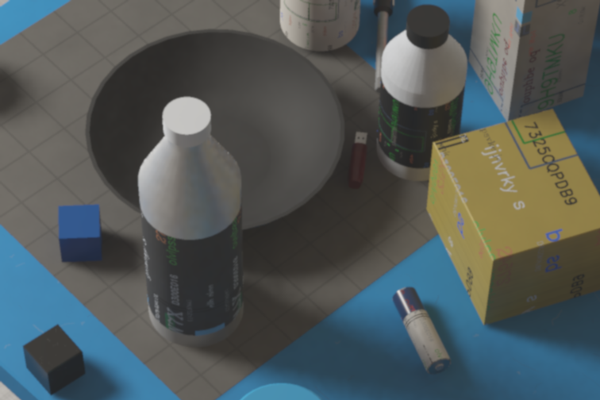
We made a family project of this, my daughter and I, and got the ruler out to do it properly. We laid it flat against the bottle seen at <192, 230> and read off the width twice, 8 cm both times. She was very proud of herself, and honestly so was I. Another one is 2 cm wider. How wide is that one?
That comes to 10 cm.
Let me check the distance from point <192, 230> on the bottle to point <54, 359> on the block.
Straight-line distance, point <192, 230> on the bottle to point <54, 359> on the block: 18 cm.
